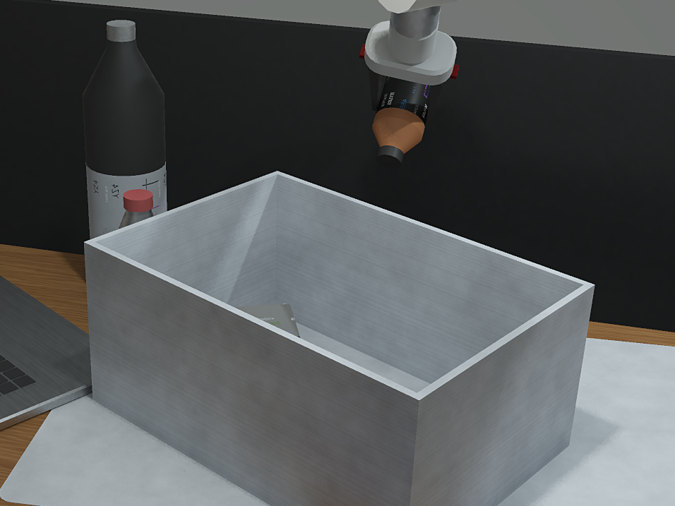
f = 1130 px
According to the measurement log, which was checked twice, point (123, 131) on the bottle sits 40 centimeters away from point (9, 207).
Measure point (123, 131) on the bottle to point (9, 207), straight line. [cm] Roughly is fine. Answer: I get 40 centimeters.
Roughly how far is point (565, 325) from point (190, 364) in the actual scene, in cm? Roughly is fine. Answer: 25 centimeters
